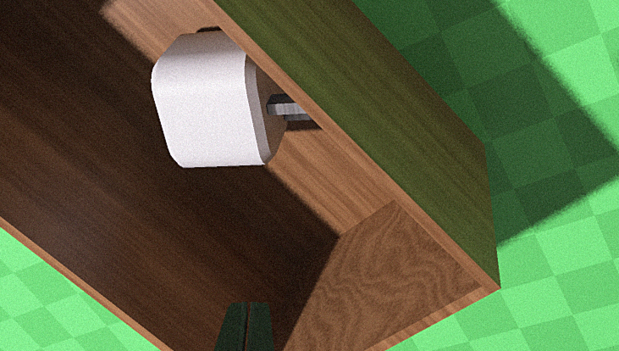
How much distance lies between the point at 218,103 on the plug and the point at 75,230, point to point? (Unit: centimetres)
Around 6.4 centimeters
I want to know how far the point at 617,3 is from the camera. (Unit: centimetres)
Around 22 centimeters
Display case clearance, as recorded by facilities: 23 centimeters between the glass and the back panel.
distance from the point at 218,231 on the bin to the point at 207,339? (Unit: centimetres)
Around 5.2 centimeters
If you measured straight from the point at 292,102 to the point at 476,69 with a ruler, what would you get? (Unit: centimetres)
Around 7 centimeters
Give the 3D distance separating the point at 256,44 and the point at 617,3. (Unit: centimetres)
Around 13.1 centimeters
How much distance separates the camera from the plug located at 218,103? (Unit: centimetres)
Around 21.6 centimeters
